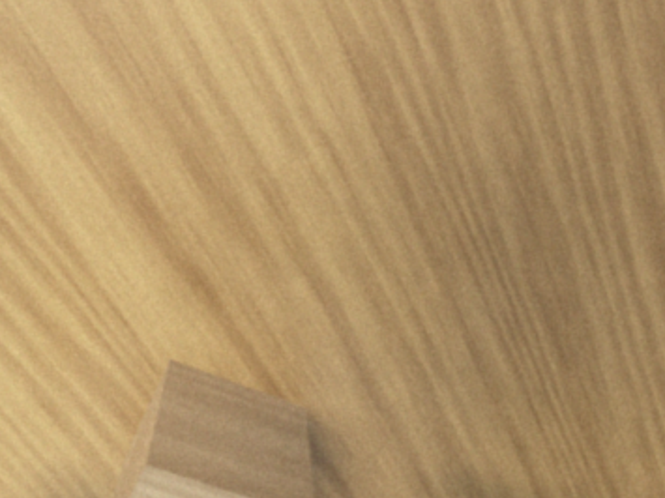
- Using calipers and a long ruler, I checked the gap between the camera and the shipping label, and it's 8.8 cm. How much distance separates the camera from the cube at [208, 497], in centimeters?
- 11.6 cm.
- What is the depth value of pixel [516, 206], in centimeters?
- 13.5 cm.
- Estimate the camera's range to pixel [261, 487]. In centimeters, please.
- 12 cm.
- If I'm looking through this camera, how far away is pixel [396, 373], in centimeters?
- 14.9 cm.
